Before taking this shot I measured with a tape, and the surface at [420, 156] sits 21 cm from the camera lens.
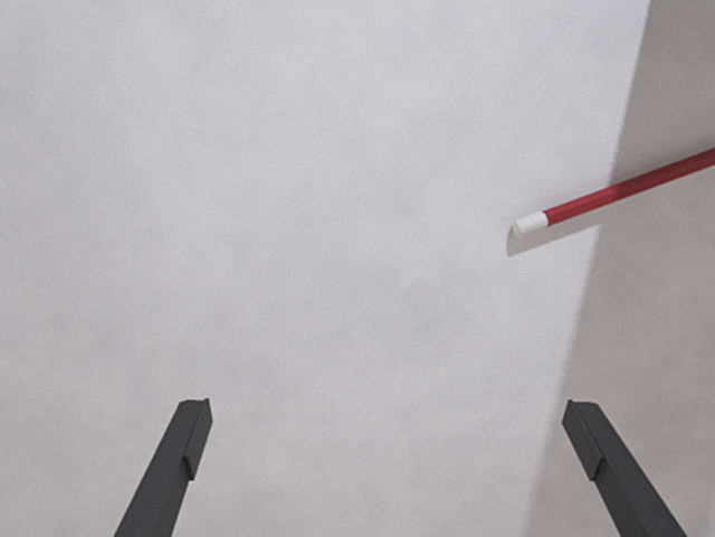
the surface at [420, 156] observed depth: 21 cm.
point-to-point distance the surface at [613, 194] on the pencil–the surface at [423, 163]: 8 cm.
